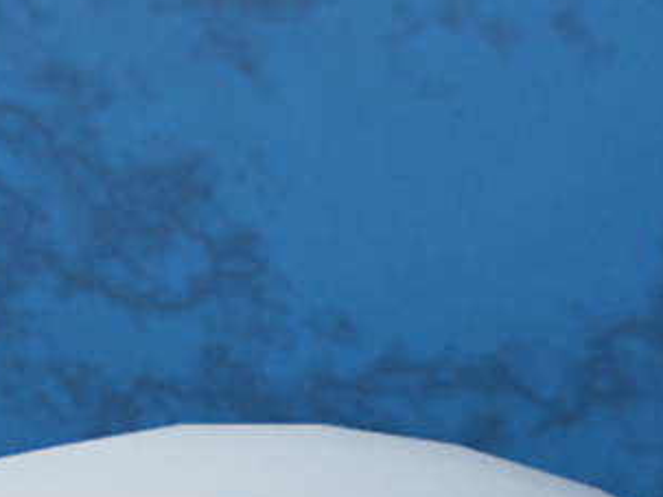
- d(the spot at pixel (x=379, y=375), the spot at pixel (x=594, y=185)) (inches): 1.4
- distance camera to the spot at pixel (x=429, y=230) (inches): 4.3
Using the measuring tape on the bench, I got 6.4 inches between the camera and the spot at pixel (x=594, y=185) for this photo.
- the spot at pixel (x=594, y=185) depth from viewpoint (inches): 6.4
